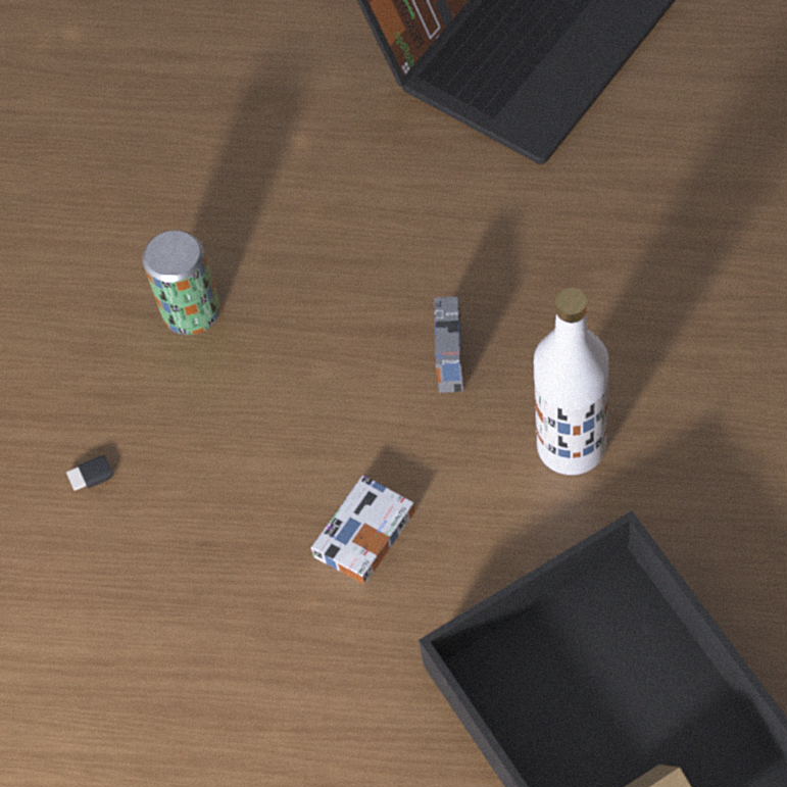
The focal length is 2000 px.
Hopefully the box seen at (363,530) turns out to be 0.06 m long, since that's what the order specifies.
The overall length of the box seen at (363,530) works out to 0.1 m.
